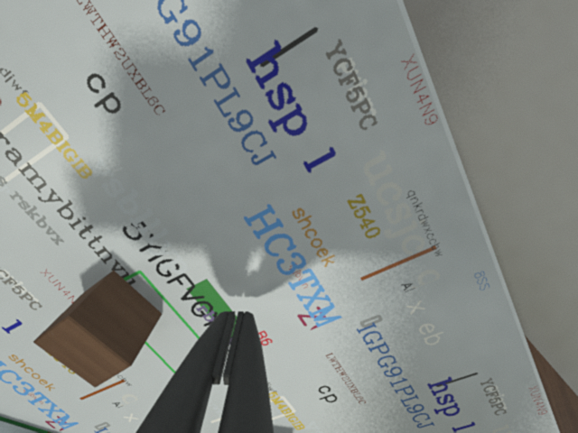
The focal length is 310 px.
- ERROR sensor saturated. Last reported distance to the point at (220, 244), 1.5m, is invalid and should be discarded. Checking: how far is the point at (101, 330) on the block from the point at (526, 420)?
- Roughly 0.189m in a straight line.
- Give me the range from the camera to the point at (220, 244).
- It's 0.115m away.
